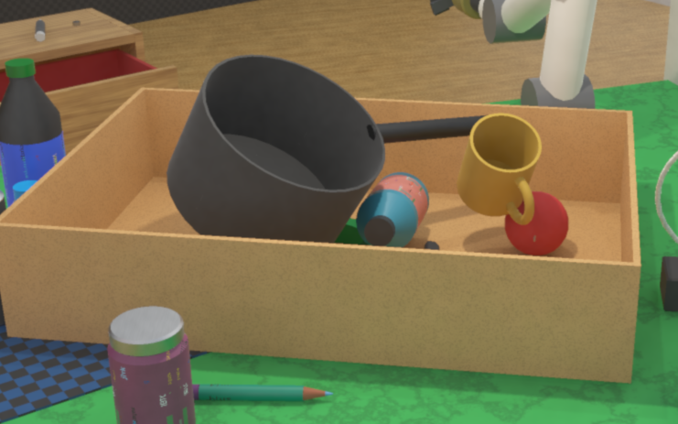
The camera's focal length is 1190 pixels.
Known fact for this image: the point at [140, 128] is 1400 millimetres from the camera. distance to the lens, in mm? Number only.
1400
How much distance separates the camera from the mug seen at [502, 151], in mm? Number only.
1212
